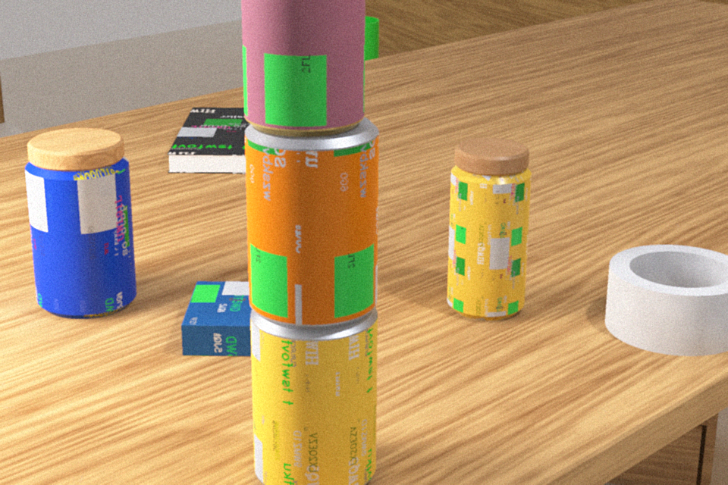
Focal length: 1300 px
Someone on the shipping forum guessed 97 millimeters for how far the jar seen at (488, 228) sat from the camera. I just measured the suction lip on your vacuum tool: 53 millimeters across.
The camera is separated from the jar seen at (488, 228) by 980 millimeters.
